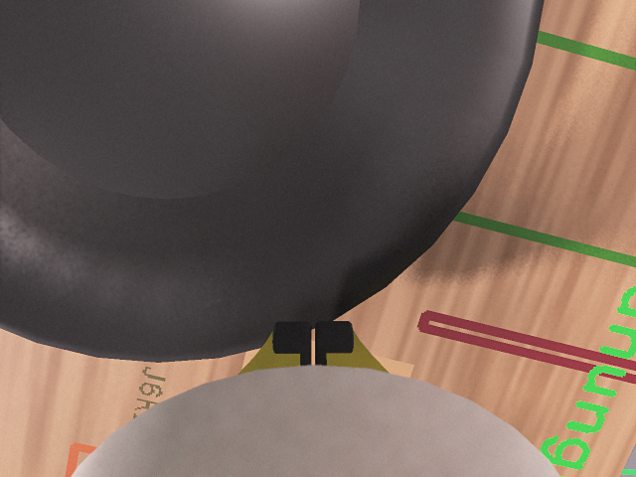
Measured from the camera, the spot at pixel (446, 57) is 6 inches away.
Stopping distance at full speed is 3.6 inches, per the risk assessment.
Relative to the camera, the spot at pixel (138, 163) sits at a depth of 7 inches.
